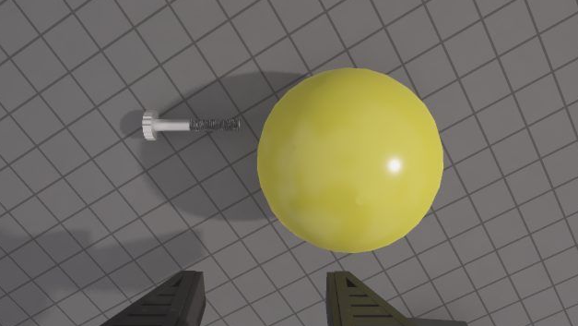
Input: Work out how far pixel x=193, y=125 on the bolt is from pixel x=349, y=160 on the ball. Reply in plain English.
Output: A string stretched from pixel x=193, y=125 on the bolt to pixel x=349, y=160 on the ball would measure 76 mm.
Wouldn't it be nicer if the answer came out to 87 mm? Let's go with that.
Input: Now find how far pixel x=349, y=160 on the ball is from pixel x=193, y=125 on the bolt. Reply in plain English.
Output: Measured point to point, pixel x=193, y=125 on the bolt and pixel x=349, y=160 on the ball are 76 mm apart.
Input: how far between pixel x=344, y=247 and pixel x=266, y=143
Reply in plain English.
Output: Pixel x=344, y=247 and pixel x=266, y=143 are 41 mm apart.
